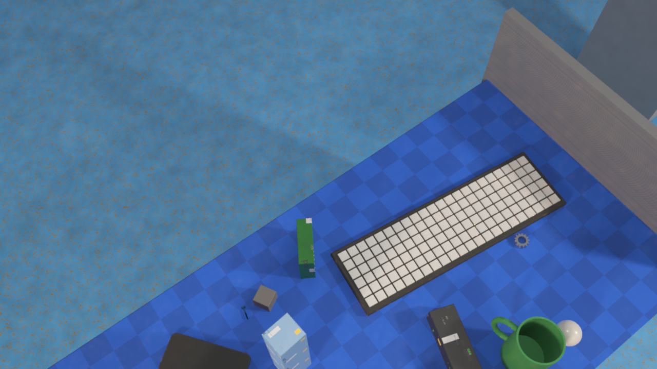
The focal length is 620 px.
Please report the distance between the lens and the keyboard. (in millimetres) Around 1119 mm.
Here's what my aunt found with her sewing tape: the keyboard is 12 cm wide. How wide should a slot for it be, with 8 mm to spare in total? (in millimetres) That comes to 128 mm.
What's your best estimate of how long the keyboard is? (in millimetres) It's 401 mm long.
